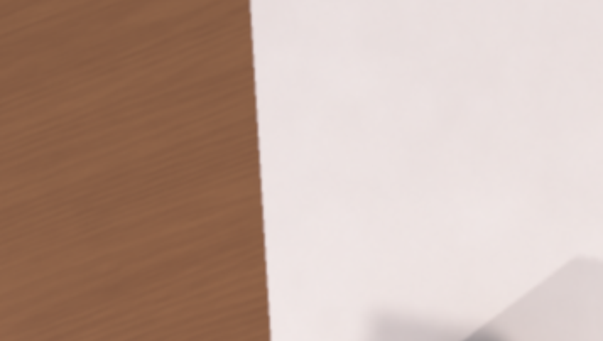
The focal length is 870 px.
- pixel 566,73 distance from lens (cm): 37.3
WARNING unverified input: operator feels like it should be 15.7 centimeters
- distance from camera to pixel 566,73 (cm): 37.3
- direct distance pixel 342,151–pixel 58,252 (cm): 13
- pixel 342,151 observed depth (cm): 38.7
